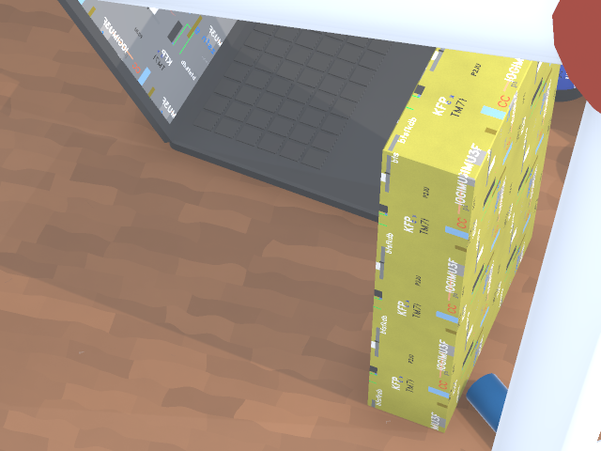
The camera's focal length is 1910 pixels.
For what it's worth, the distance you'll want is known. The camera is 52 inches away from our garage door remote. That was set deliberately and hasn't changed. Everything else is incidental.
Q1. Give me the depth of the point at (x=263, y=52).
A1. 61.9 inches

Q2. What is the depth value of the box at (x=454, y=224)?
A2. 46.3 inches

